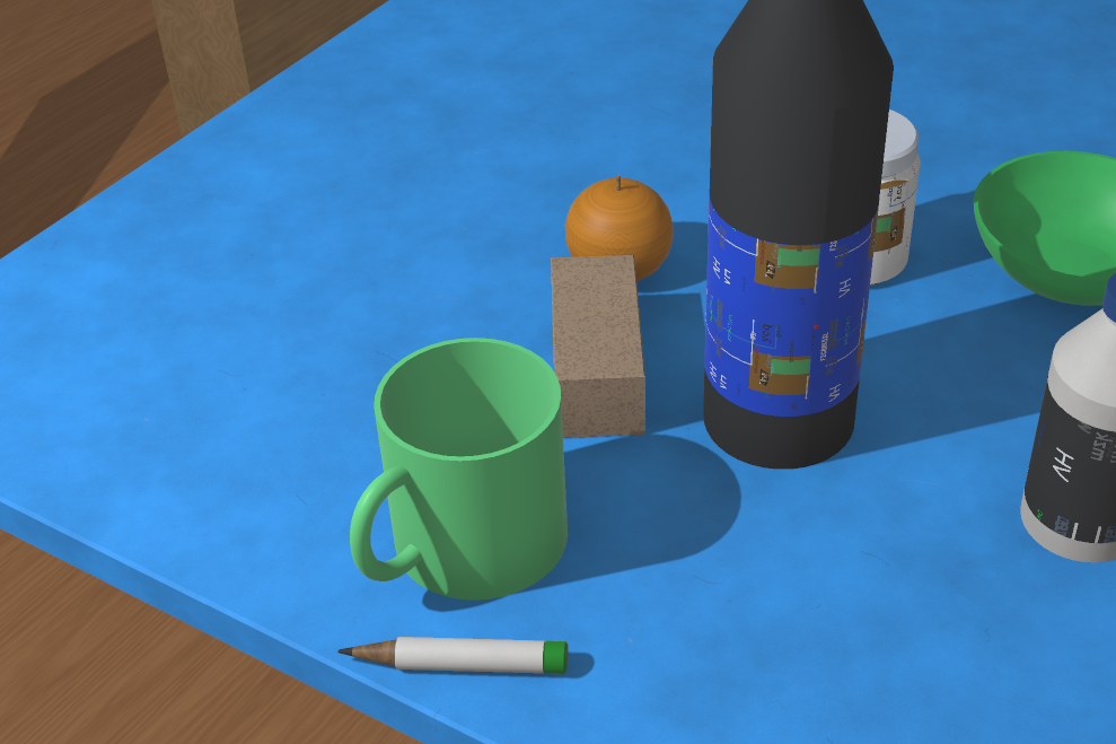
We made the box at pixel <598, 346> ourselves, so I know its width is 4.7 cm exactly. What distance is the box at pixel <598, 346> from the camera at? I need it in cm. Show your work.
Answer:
Real size ≈ 4.7 cm (as stated)
Endpoints: (553, 348), (641, 344)
Size in pixels = √((641 - 553)² + (348 - 344)²) = 88 px
Focal length ≈ 1650 px
Distance from the camera = focal length × real size / size in pixels = 1650 × 4.7 / 88 = 88.1 cm
